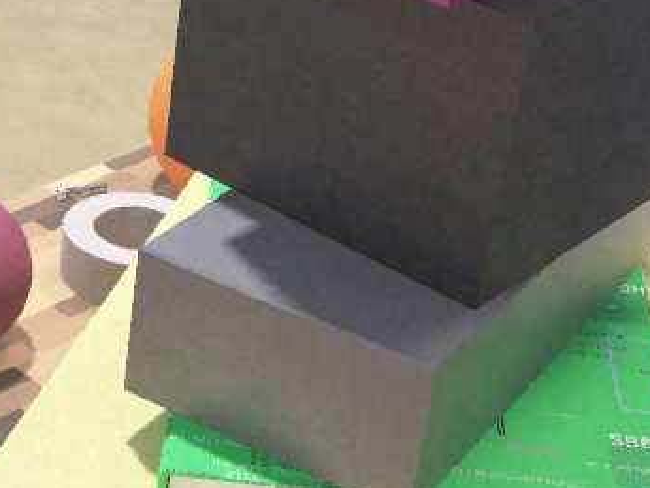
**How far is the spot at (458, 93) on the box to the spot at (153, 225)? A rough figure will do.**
31 centimeters

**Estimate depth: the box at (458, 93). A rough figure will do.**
39 centimeters

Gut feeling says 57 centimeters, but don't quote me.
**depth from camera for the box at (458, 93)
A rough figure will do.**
39 centimeters

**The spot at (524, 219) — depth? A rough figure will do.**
40 centimeters

